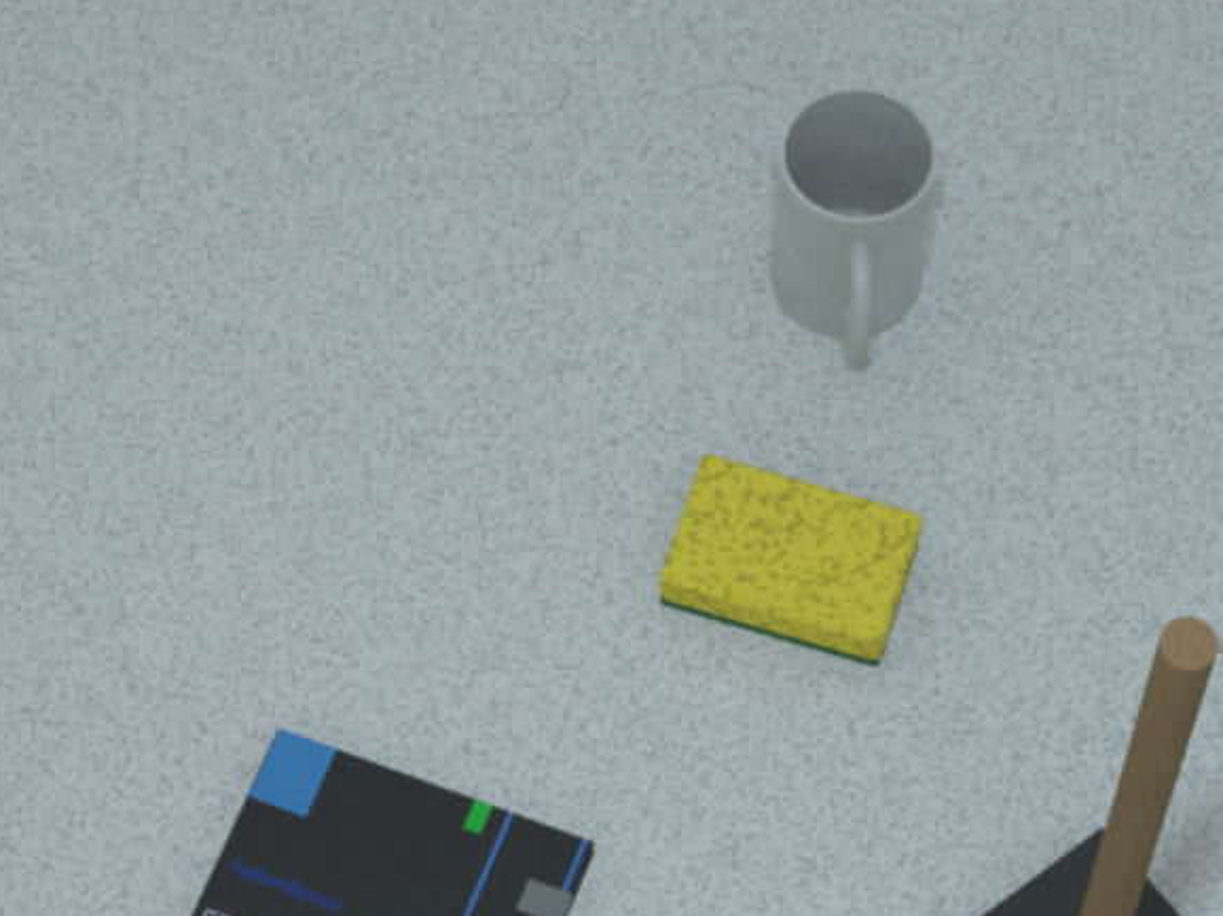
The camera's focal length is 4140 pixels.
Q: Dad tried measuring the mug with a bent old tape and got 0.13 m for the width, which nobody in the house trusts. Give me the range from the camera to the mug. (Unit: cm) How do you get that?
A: Actual size: about 6.9 cm
Edges: (776, 212), (927, 232)
Apparent size = sqrt((927 - 776)^2 + (232 - 212)^2) = 152 px
Depth = focal length * actual size / apparent size = 4140 * 6.9 / 152 = 187.9 cm
